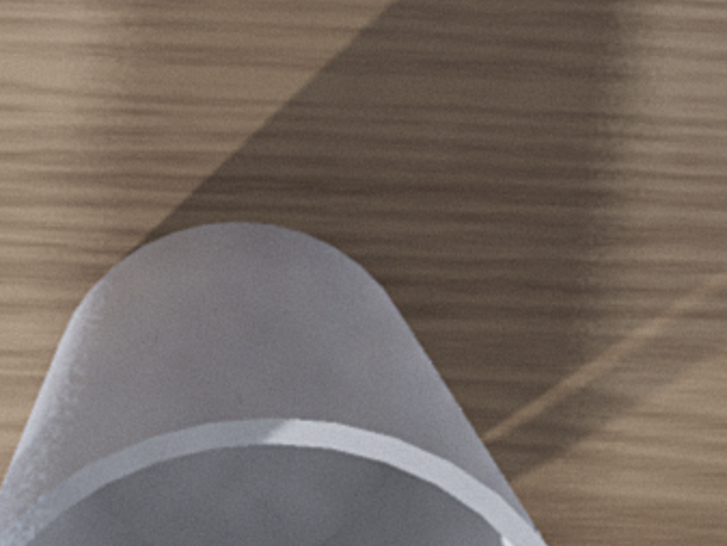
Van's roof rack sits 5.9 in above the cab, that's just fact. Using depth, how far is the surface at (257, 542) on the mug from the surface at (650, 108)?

The 3D distance between the surface at (257, 542) on the mug and the surface at (650, 108) comes to 4.9 in.

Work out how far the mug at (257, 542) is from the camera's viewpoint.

The range from the camera to the mug at (257, 542) is 8.5 in.

